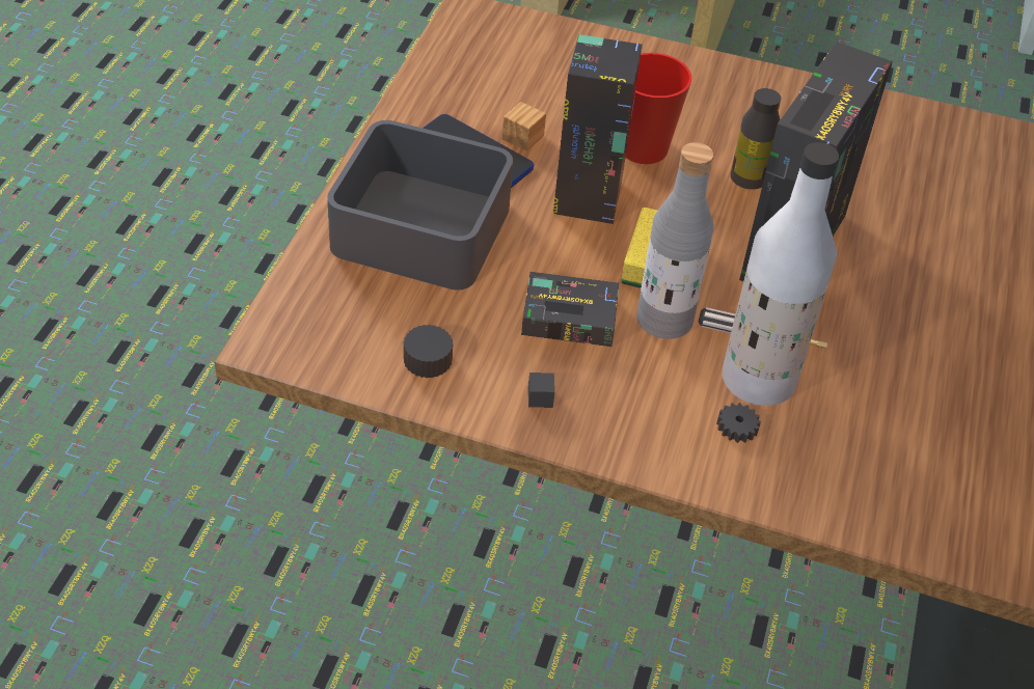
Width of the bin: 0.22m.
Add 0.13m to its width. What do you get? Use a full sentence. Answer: It works out to 0.35m.
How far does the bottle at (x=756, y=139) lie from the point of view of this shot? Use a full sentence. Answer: Measured from the camera, the bottle at (x=756, y=139) is 1.89m away.
